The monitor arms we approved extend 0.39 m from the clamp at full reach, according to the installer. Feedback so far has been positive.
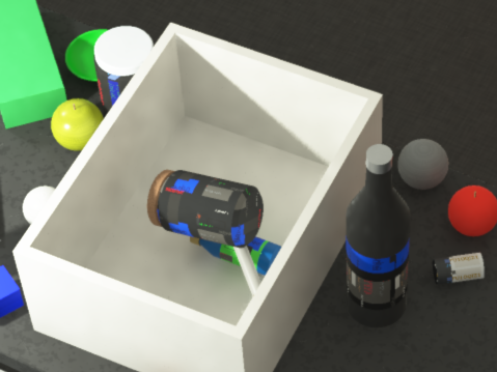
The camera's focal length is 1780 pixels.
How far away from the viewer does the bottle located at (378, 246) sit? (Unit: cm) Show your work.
Actual size: about 7.4 cm
Edge pixels: (347, 235), (409, 235)
Apparent size = 409 - 347 = 62 px
Distance = focal length * actual size / apparent size = 1780 * 7.4 / 62 = 212.5 cm
